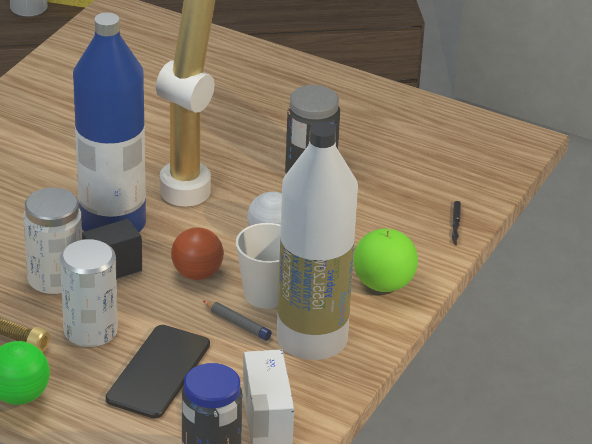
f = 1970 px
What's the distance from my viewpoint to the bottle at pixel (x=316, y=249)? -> 7.5 feet
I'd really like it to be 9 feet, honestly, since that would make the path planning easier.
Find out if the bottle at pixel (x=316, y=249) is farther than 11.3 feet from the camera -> no
